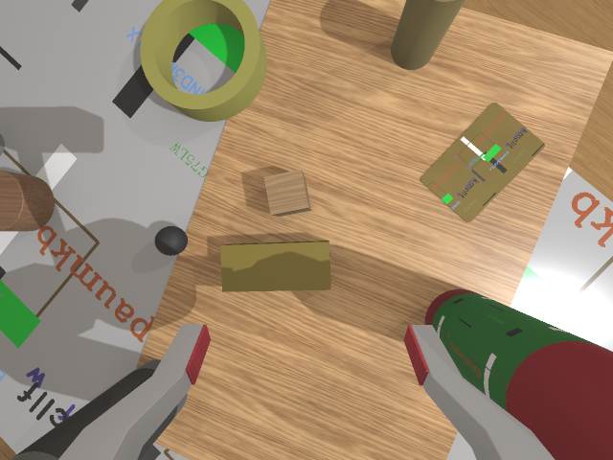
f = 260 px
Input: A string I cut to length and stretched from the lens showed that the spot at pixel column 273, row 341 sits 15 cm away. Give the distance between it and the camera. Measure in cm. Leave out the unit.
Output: 15
